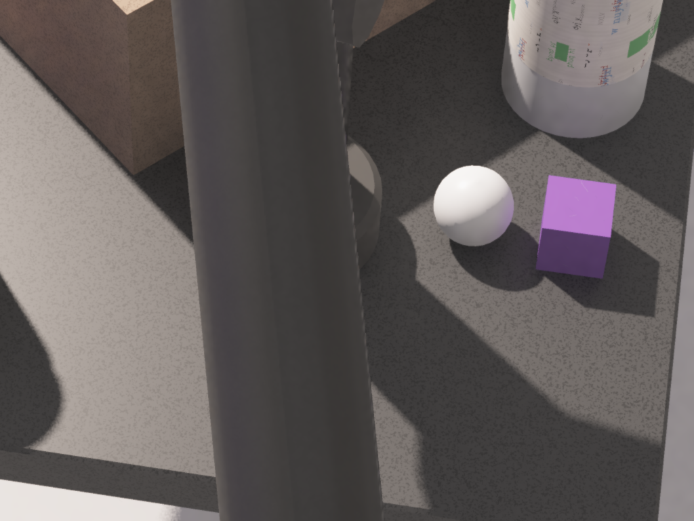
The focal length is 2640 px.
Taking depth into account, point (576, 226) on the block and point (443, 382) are 10 cm apart.
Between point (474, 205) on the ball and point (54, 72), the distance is 23 cm.
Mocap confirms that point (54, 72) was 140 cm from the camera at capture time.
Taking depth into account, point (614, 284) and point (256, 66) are 52 cm apart.
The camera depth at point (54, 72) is 140 cm.
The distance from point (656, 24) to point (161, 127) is 26 cm.
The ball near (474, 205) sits 133 cm from the camera.
